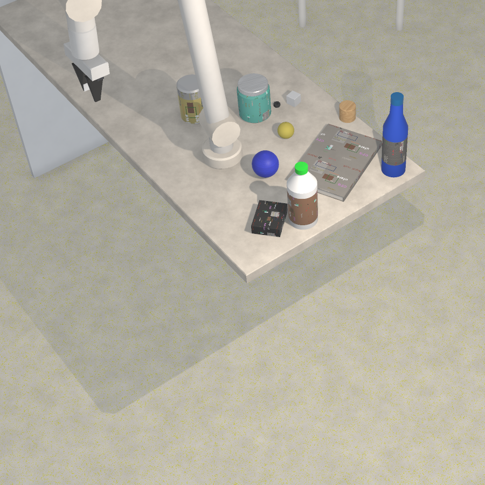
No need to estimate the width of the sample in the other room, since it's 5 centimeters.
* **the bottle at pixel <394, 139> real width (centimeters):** 6
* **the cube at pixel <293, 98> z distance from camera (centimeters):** 271
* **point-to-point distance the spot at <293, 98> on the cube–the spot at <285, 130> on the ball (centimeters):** 13
